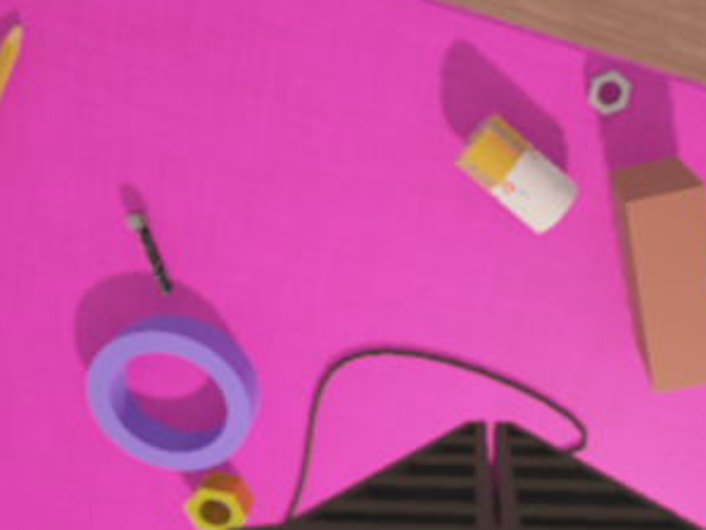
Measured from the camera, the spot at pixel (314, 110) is 41.8 centimeters away.
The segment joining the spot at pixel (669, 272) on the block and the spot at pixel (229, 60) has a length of 25.8 centimeters.
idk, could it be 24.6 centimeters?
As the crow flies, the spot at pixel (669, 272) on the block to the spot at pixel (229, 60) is 25.8 centimeters.
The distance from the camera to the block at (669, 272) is 35.3 centimeters.
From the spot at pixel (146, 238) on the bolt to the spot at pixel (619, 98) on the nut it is 28.2 centimeters.
